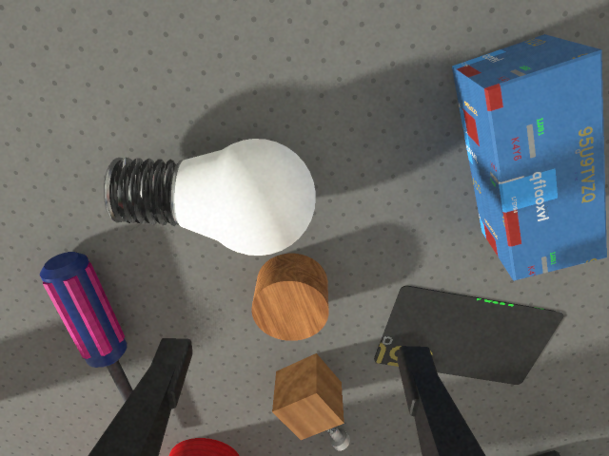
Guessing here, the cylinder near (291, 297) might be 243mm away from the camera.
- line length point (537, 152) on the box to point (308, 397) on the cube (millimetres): 153
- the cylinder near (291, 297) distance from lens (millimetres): 198
